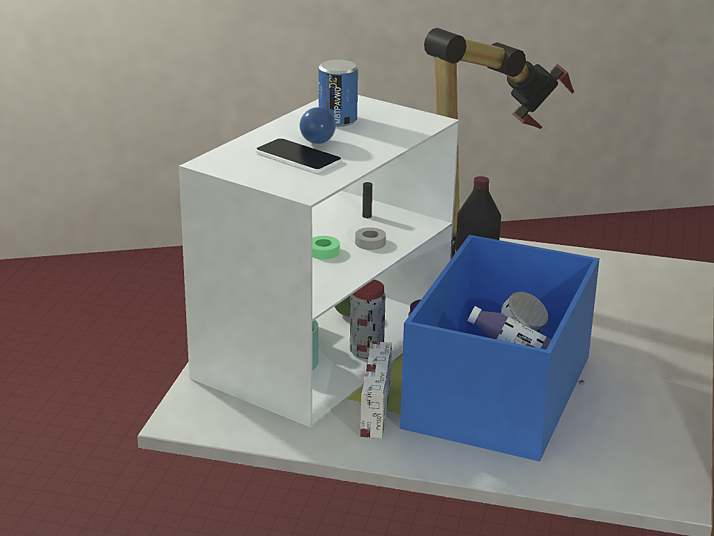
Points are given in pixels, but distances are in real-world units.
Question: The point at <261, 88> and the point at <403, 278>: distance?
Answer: Measured in 3D, the distance from the point at <261, 88> to the point at <403, 278> is 2.05 m.

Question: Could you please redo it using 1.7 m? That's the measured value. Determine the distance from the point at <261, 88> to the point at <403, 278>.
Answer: Measured in 3D, the distance from the point at <261, 88> to the point at <403, 278> is 1.7 m.

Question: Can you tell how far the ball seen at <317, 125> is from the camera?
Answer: Along the camera's viewing axis, the ball seen at <317, 125> is 1.98 m out.

